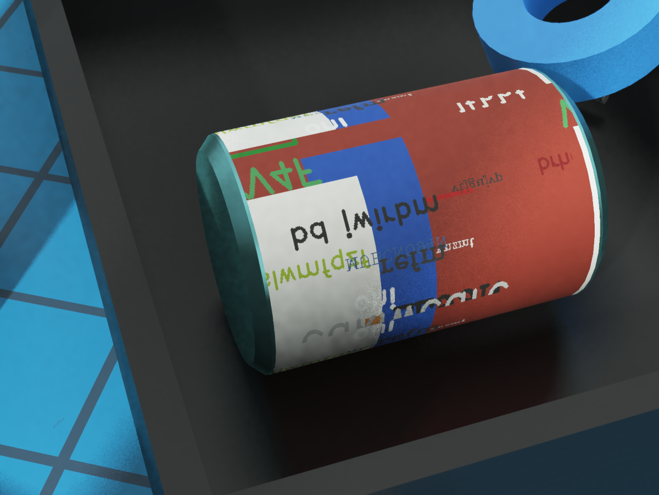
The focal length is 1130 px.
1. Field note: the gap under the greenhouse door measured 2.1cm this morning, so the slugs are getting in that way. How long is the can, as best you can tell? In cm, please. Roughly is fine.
12cm.
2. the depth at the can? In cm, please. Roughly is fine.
31cm.
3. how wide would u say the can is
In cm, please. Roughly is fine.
7cm.
